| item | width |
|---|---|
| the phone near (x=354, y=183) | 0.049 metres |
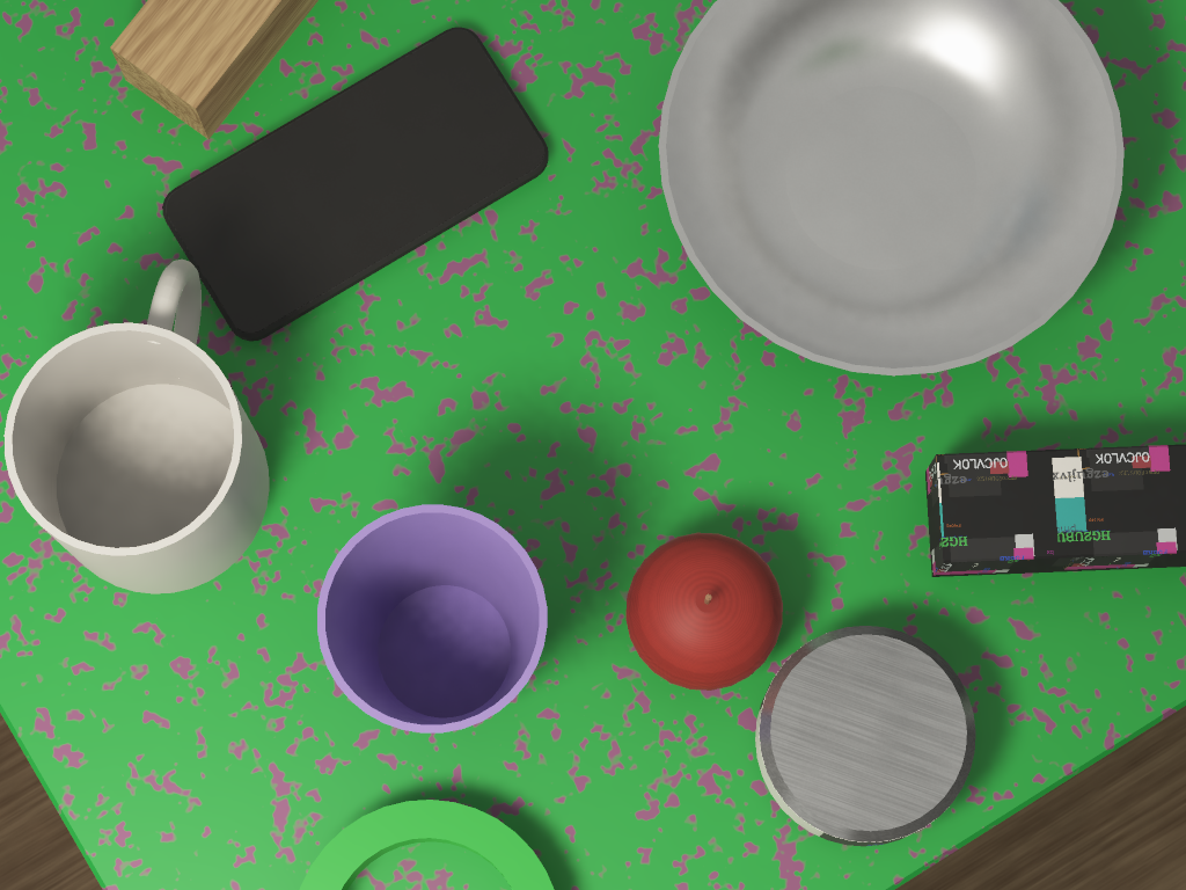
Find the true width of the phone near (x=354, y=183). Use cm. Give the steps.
Physical span = 4.9 cm (as stated)
So the width is 4.9 cm.
